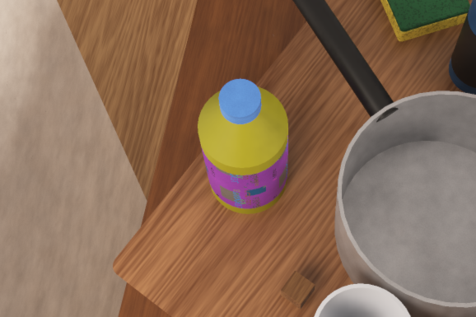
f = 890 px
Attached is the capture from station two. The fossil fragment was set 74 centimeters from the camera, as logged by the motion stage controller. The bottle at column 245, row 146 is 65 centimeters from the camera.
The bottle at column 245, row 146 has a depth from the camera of 65 centimeters.
